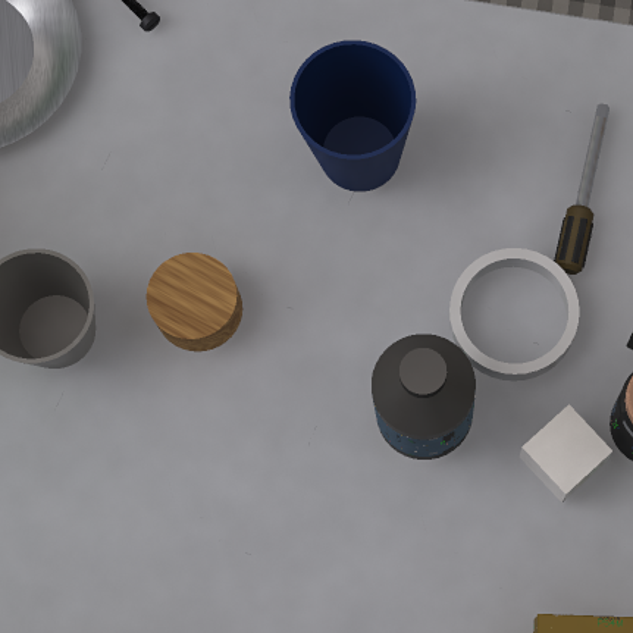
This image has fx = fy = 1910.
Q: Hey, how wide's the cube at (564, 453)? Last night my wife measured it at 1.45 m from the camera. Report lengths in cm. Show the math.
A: Depth = 145.0 cm (your figure)
Edges: (539, 476), (591, 429)
Size in the image = sqrt((591 - 539)**2 + (476 - 429)**2) = 70 px
True size = depth * size in the image / focal length = 145.0 * 70 / 1910 = 5.3 cm
